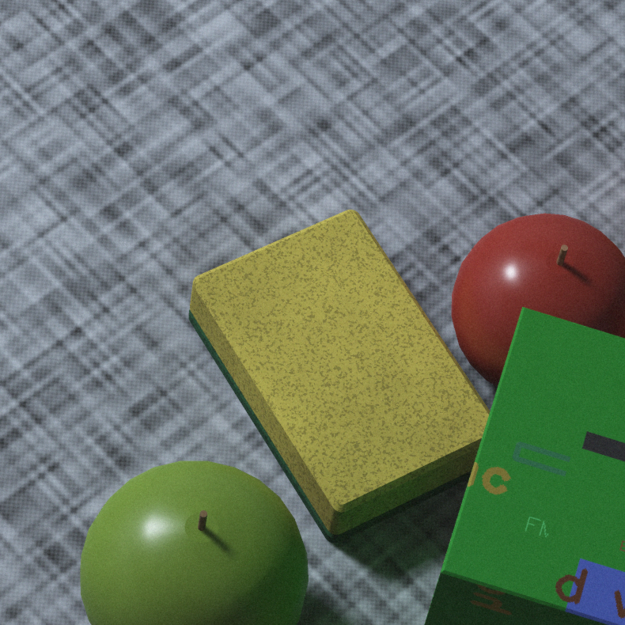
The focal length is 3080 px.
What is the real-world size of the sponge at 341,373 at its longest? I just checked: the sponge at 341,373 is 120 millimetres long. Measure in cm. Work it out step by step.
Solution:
Physical span ≈ 12.0 cm, as given
Answer: 12.0 cm
